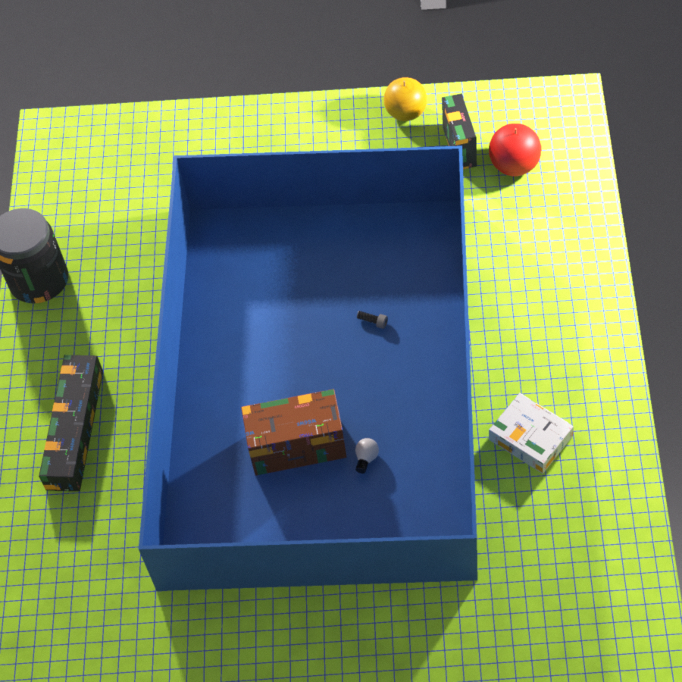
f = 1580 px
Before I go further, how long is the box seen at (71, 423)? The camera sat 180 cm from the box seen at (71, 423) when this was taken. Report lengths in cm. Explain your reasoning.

Distance from the camera ≈ 180.0 cm (from the question)
Endpoints: (58, 490), (84, 355)
Apparent size = √((84 - 58)² + (490 - 355)²) = 137 px
True size = distance from the camera × apparent size / focal length = 180.0 × 137 / 1580 = 15.6 cm
